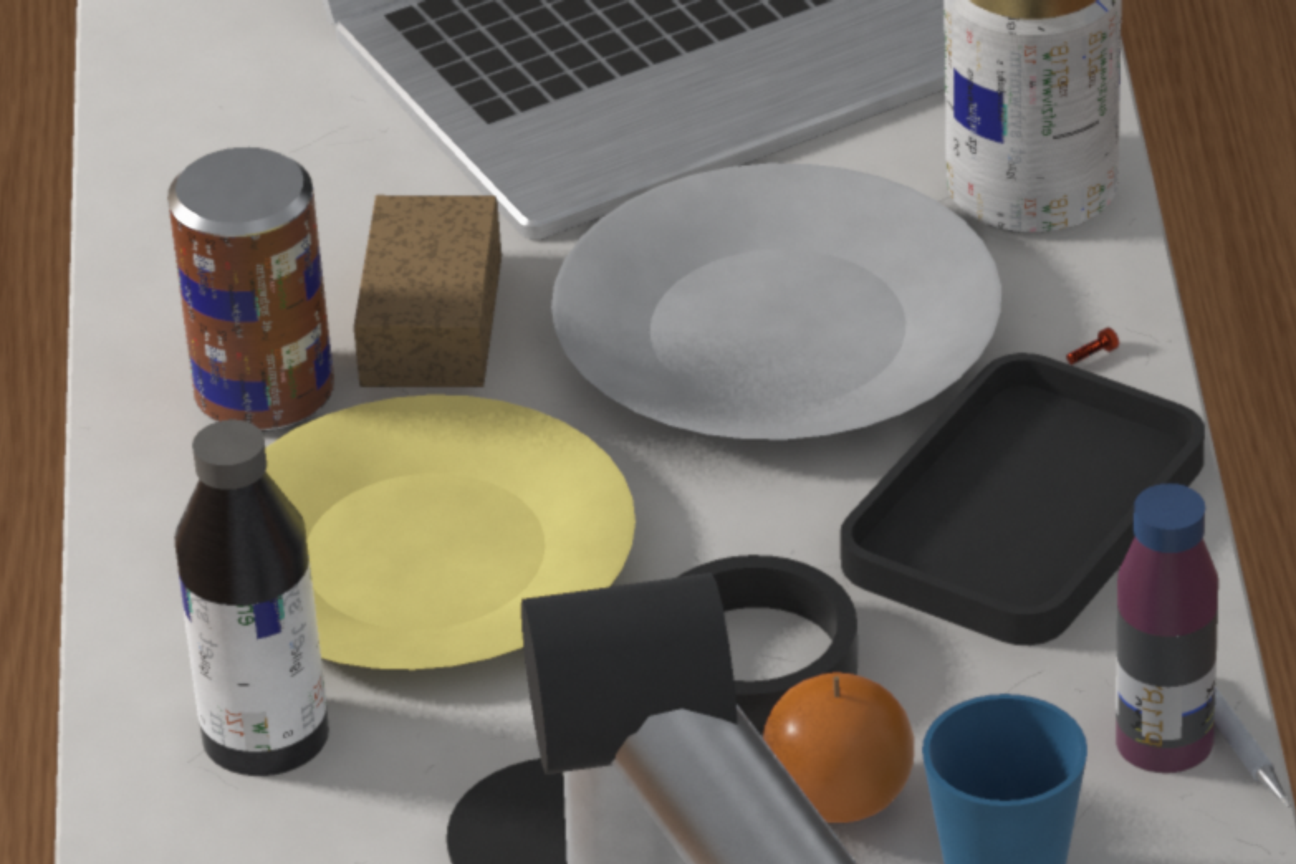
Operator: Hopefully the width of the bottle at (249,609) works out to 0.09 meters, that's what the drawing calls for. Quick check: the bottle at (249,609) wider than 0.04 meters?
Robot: Yes
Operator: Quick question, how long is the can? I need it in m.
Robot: 0.13
